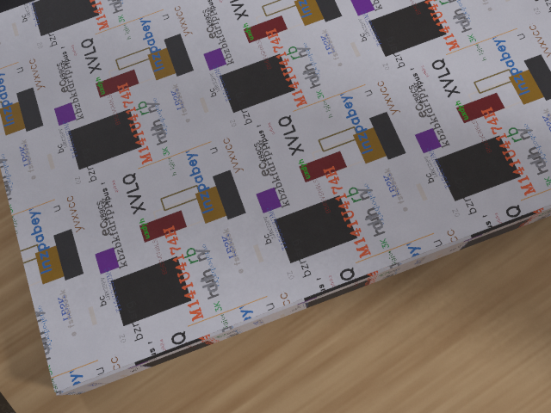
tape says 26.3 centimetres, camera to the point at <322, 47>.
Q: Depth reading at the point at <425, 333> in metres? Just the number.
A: 0.249
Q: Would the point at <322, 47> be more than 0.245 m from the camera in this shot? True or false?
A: True
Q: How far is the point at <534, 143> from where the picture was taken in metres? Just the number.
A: 0.244
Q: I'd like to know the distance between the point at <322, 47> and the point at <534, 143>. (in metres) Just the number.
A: 0.096
